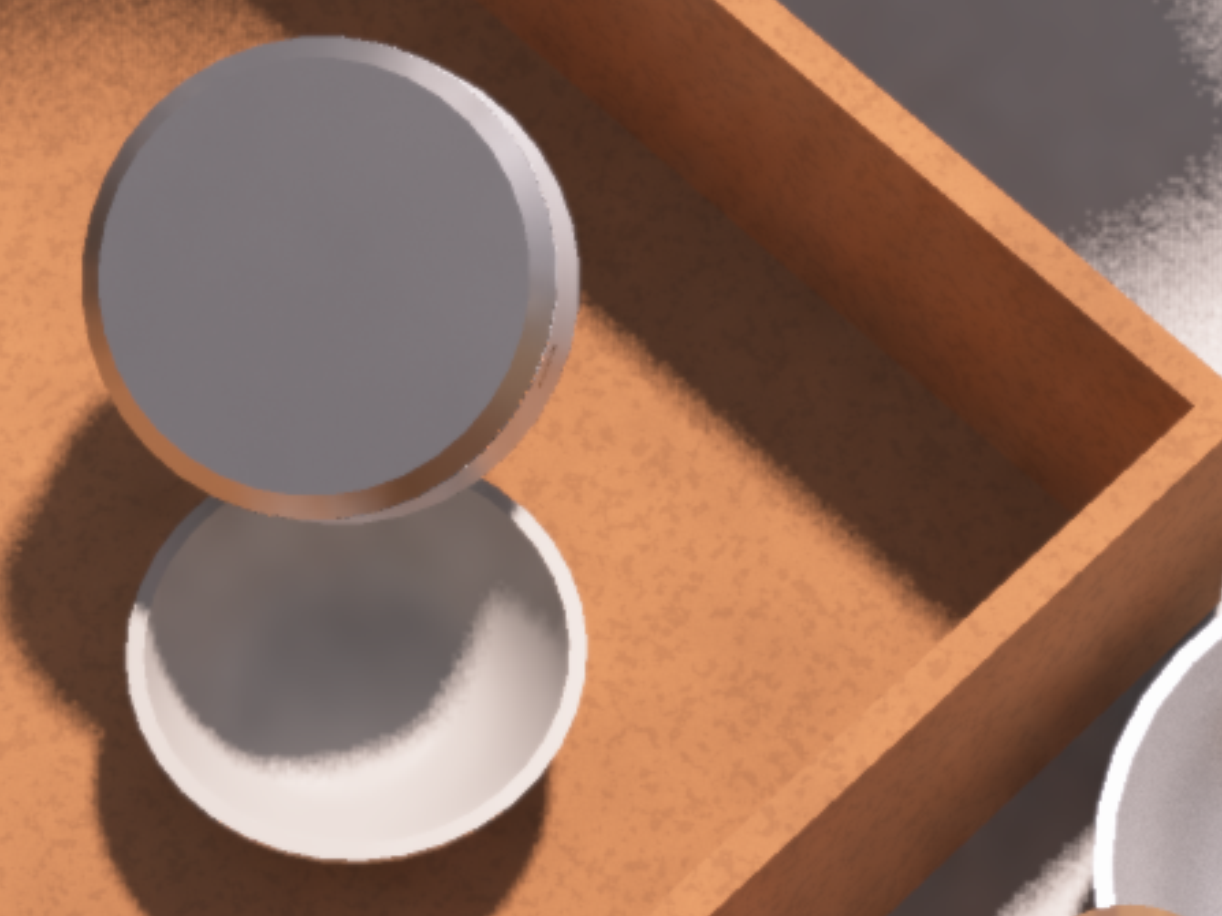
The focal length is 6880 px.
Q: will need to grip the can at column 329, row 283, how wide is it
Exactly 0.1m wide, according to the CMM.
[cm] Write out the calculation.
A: True size = 10.0 cm (given)
Answer: 10.0 cm
